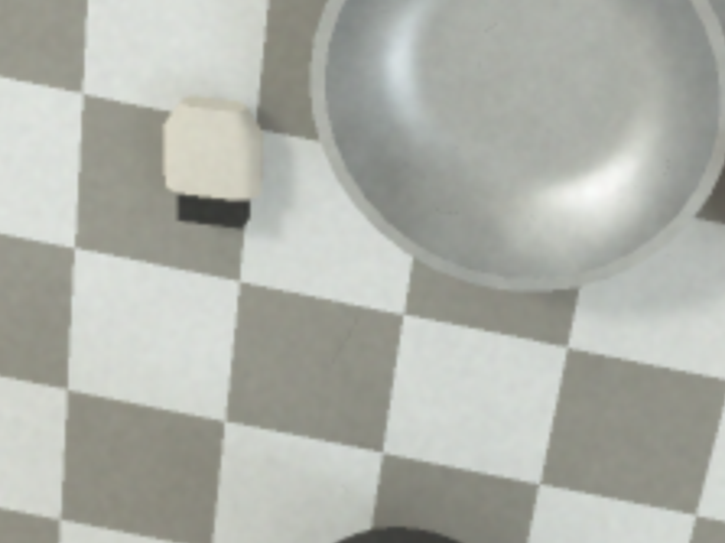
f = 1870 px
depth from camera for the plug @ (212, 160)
40.9 cm.
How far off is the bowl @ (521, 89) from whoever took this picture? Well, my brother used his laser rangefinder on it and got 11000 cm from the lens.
About 39.3 cm, going by the photo. Is 11000 cm a typo?
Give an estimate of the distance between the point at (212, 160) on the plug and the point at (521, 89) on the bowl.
6.9 cm.
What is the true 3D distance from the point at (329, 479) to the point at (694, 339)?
9.6 cm.
